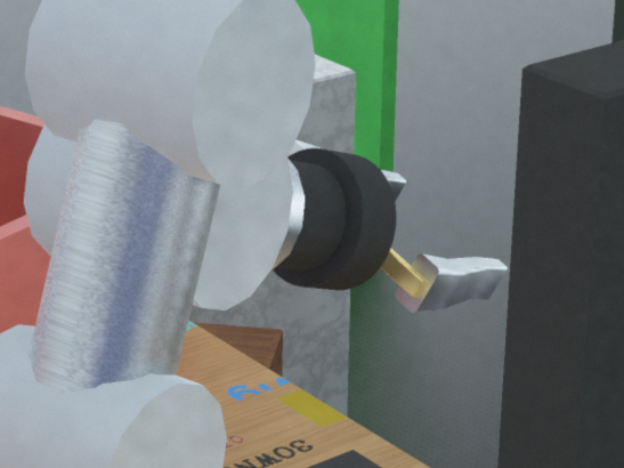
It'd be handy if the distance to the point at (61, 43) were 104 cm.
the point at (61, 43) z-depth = 87 cm
